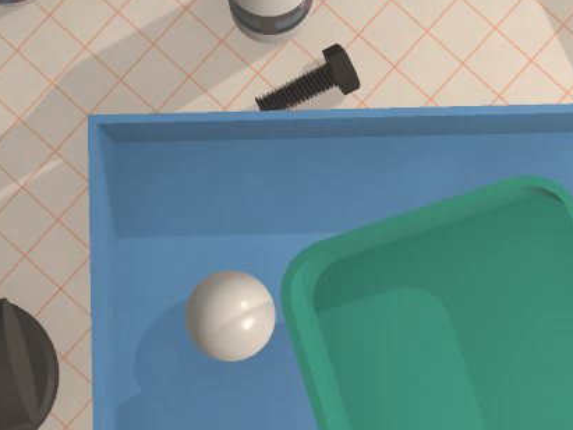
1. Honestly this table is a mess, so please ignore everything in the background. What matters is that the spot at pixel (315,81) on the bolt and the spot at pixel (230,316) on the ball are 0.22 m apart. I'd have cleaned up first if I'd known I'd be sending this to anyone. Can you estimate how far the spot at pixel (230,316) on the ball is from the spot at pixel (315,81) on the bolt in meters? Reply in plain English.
Straight line: 0.22 meters.
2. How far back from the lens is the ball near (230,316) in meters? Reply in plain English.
The depth is 1.57 meters.
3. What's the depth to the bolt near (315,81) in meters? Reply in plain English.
The camera is 1.64 meters from the bolt near (315,81).
